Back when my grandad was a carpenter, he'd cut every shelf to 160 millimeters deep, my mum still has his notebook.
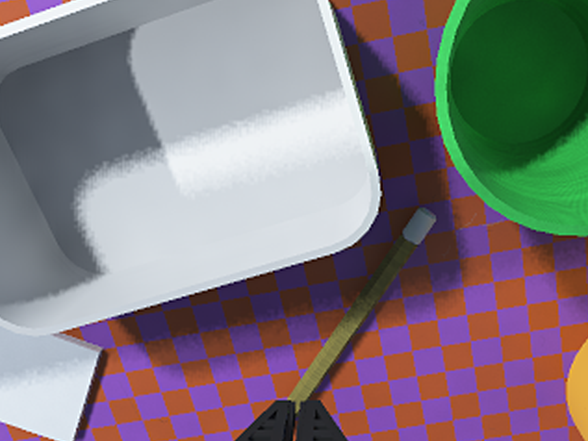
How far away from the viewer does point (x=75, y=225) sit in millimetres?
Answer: About 262 millimeters
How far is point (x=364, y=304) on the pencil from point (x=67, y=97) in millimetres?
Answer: About 148 millimeters
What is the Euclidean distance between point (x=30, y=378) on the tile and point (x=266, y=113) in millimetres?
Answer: About 168 millimeters
